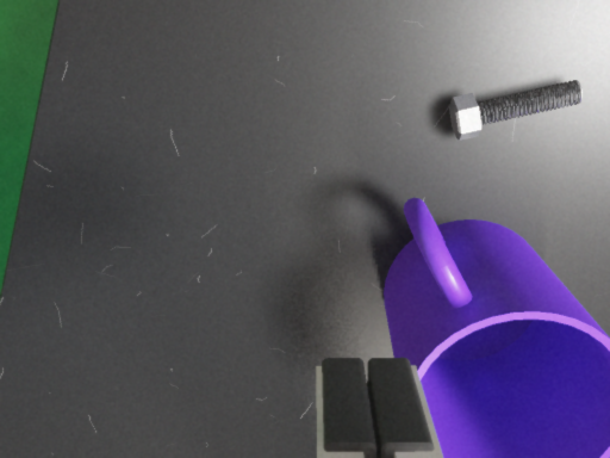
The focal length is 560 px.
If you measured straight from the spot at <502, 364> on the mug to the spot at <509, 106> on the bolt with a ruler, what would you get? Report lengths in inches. About 5.6 inches.
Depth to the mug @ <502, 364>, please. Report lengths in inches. About 12.4 inches.
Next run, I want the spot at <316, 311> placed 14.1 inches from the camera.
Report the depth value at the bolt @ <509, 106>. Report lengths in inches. About 10.5 inches.
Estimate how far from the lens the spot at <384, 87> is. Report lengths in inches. About 11 inches.
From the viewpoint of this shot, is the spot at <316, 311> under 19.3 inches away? Yes.
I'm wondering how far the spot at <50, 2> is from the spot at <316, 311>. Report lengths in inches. About 39.9 inches.
